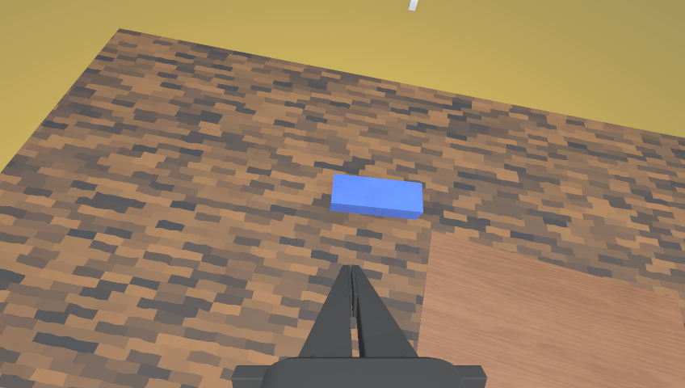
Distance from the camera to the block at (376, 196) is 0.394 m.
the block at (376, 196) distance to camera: 0.394 m
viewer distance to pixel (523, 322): 0.368 m
